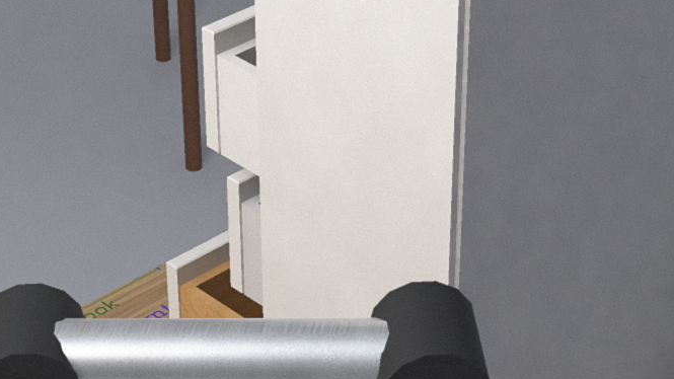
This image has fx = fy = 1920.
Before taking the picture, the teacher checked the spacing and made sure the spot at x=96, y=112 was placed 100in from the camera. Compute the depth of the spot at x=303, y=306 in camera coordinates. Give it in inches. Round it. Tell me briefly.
The camera is 38in from the spot at x=303, y=306.
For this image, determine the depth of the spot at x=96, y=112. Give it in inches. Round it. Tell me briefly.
The depth is 100in.
